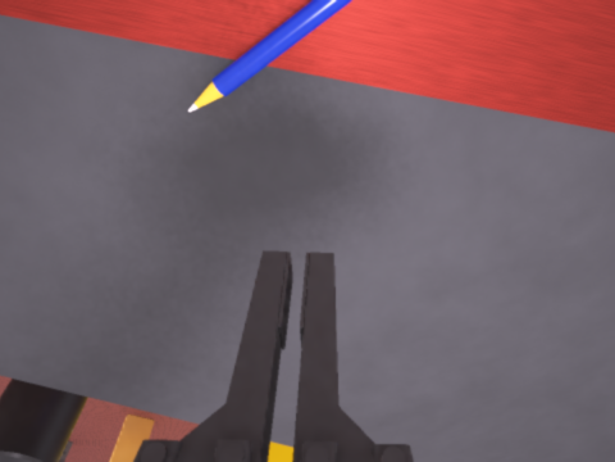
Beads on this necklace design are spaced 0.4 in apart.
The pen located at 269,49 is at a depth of 7.7 in.
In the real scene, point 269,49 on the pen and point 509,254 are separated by 8.9 in, point to point.
